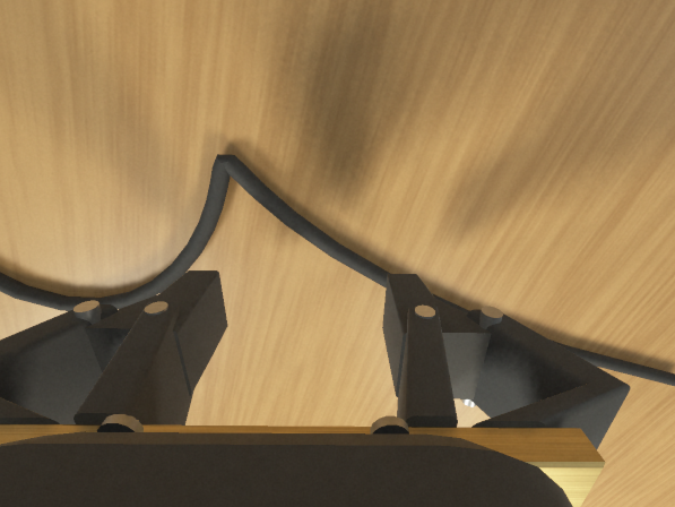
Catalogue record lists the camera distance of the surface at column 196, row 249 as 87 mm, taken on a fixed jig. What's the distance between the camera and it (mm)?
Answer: 87 mm
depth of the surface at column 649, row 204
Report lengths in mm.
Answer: 85 mm
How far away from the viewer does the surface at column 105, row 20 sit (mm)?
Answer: 68 mm
